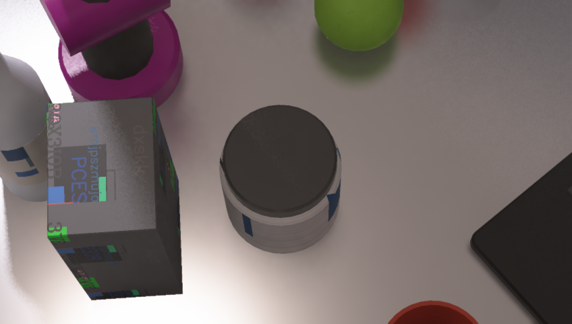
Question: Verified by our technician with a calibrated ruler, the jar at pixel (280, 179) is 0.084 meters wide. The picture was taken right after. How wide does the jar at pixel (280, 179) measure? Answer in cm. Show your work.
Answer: Real span ≈ 8.4 cm (from the question)
No estimate is needed, so the answer is 8.4 cm.
